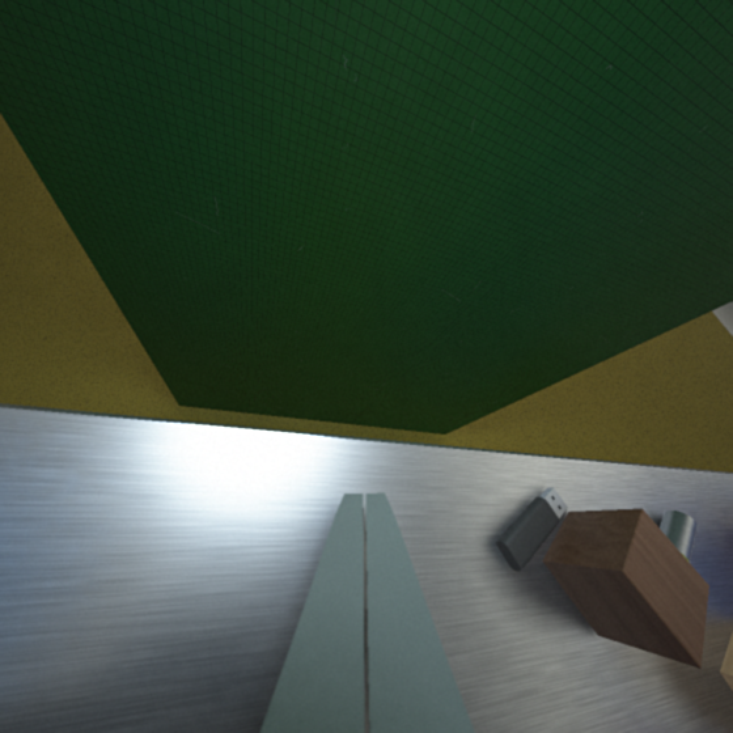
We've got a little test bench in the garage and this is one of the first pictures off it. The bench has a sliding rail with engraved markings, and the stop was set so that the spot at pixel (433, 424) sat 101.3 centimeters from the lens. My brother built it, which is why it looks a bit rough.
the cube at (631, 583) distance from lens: 10.7 centimeters.
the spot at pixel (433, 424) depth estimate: 101.3 centimeters.
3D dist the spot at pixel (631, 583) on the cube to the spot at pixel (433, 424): 92.6 centimeters.
